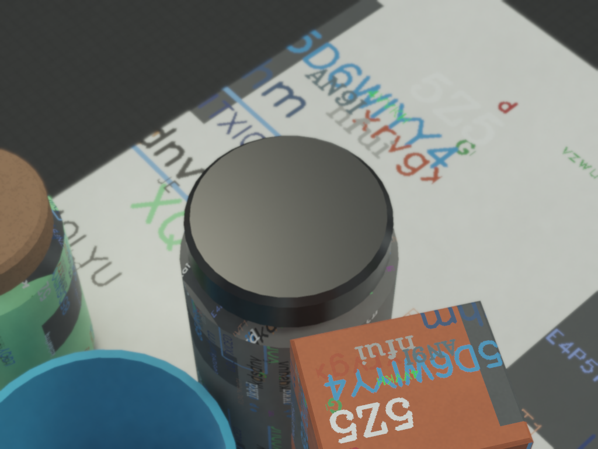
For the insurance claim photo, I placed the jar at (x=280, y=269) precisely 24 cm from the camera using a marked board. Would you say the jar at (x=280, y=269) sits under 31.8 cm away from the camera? yes
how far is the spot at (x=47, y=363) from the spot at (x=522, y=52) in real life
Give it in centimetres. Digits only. 21.7
